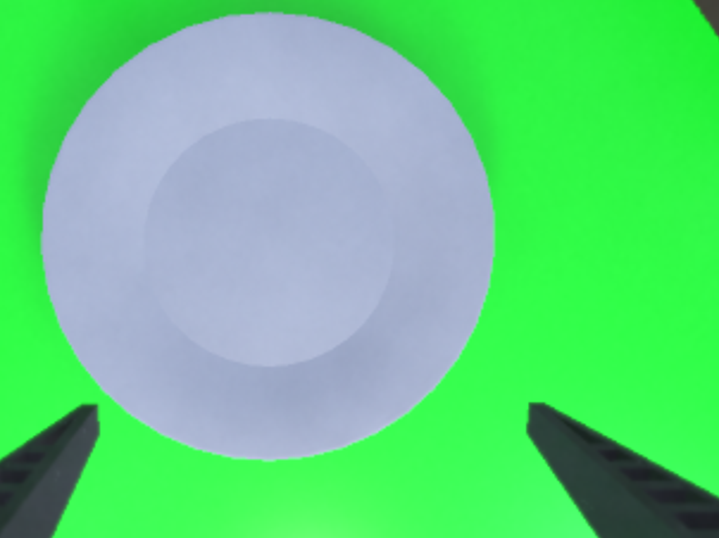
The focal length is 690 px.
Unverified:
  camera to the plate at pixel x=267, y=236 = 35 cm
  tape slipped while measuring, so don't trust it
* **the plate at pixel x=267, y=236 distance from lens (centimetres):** 41.8
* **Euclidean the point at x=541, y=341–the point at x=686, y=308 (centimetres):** 9.5
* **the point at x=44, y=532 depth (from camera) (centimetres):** 11.7
